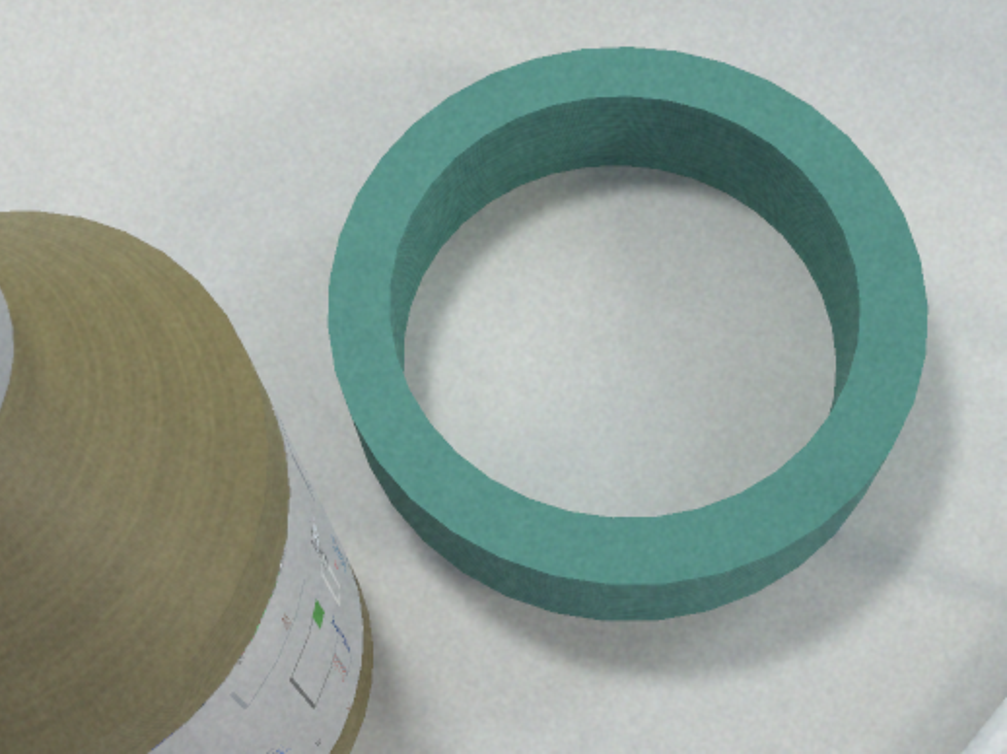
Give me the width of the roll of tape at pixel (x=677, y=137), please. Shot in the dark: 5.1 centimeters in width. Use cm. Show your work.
Depth: about 24.1 cm
Endpoints: (356, 430), (908, 230)
Size in the image = sqrt((908 - 356)^2 + (430 - 230)^2) = 587 px
Focal length: about 1490 px
Real size = depth * size in the image / focal length = 24.1 * 587 / 1490 = 9.5 cm
